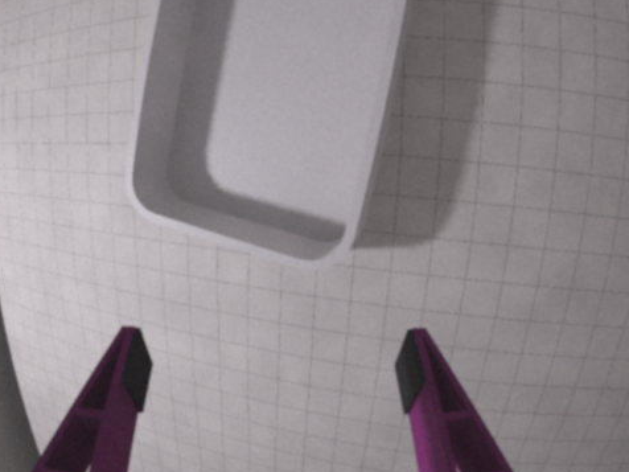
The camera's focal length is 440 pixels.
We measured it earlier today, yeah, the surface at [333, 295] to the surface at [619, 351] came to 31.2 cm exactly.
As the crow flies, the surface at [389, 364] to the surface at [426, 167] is 20.2 cm.
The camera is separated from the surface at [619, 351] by 37.1 cm.
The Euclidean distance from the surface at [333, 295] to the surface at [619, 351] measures 31.2 cm.
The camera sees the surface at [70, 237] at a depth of 51 cm.
